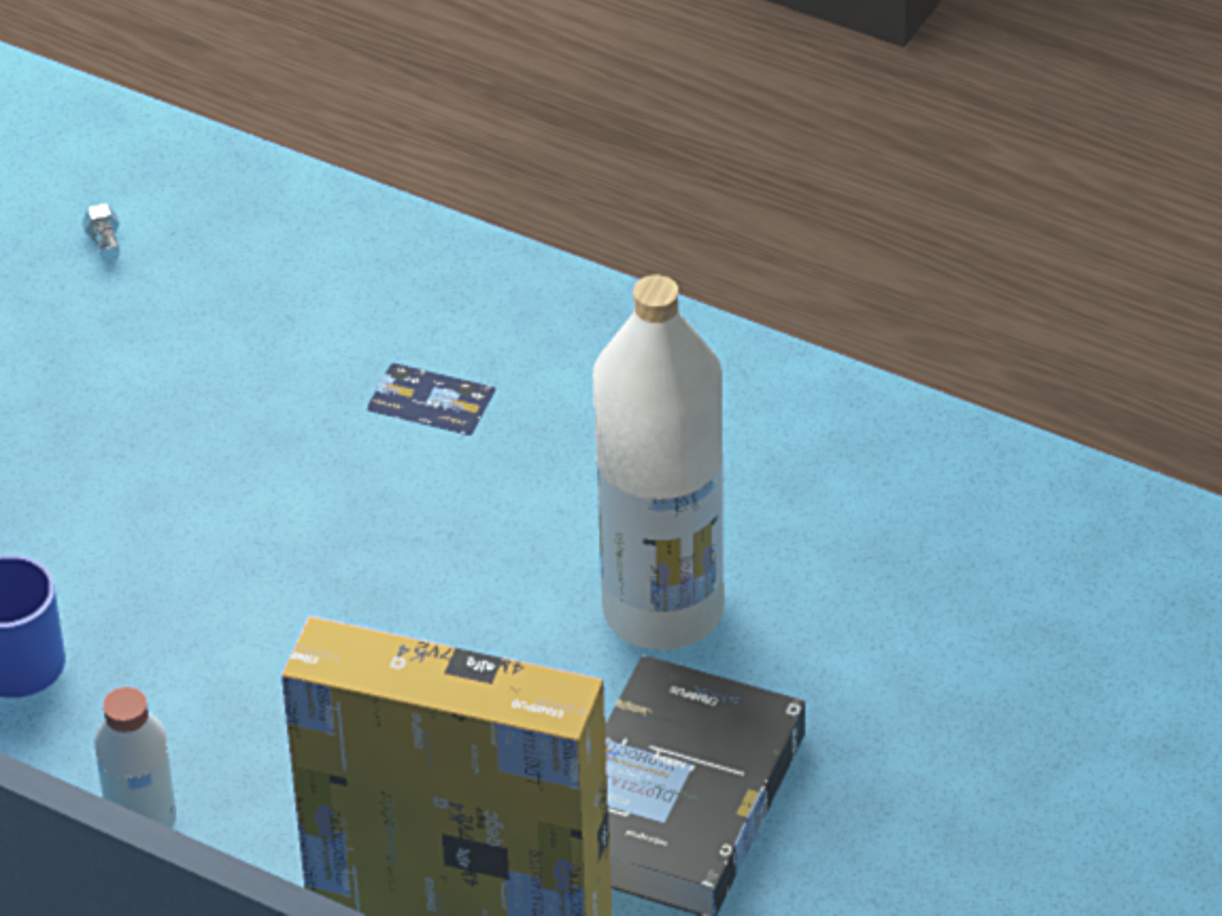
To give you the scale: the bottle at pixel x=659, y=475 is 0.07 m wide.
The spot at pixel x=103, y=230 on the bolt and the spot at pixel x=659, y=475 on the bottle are 0.52 m apart.
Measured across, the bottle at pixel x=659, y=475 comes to 0.07 m.
